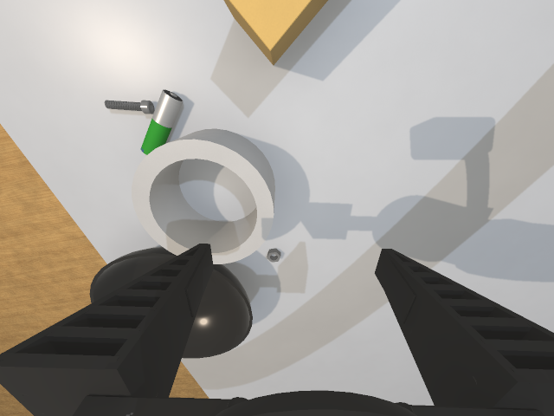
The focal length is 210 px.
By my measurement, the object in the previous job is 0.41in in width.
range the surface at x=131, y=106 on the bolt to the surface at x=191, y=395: 90.8in
